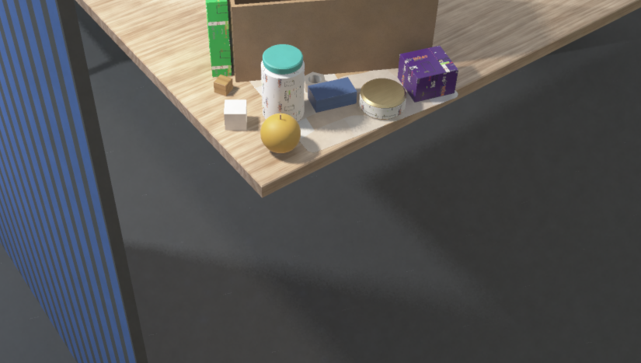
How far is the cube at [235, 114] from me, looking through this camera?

1.57 m.

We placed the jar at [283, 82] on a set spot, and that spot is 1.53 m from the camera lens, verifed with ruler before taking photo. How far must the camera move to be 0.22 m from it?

1.31 m.

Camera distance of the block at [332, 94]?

1.63 m.

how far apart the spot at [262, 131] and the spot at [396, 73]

0.34 m.

